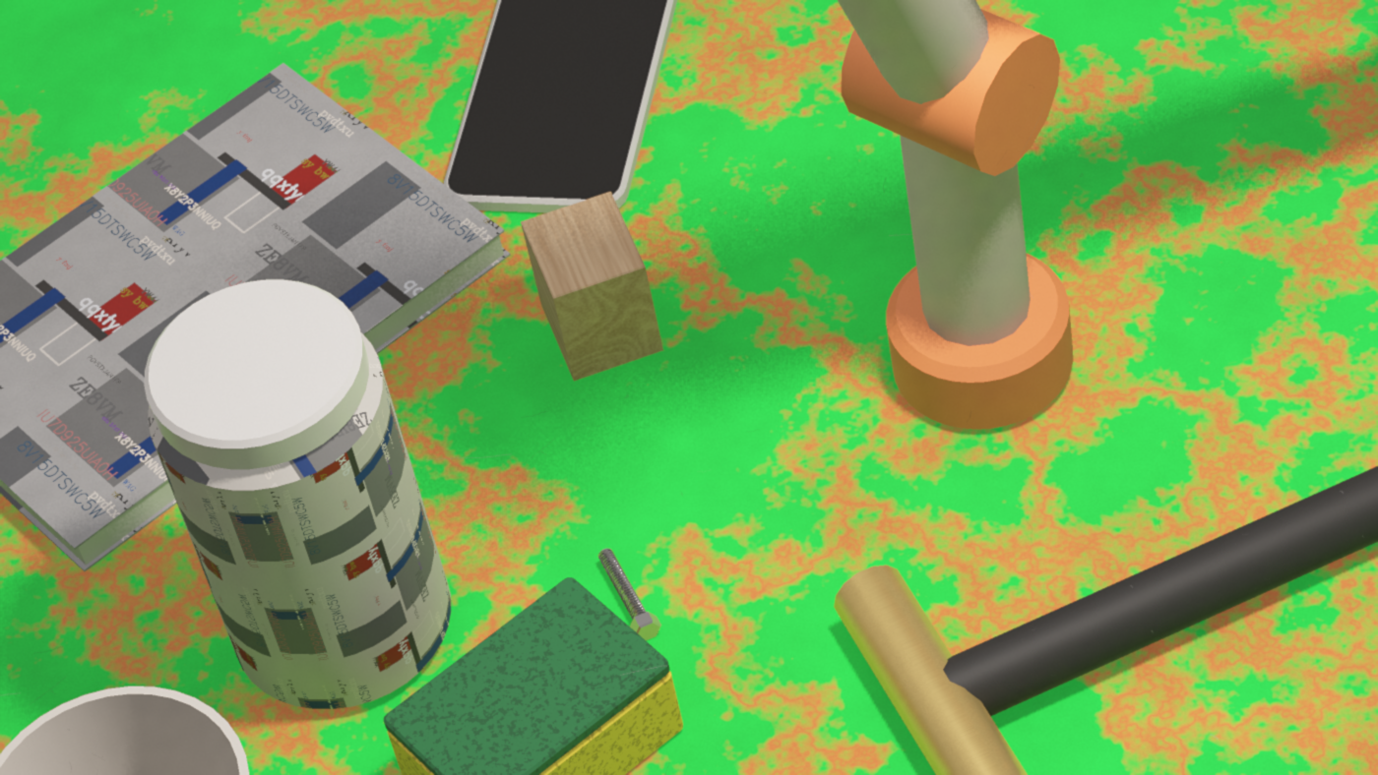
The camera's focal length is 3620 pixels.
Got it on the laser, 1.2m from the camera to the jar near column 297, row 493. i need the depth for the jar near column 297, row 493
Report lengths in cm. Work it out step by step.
Distance from the camera ≈ 120.0 cm (given)
No estimate is needed, so the answer is 120.0 cm.
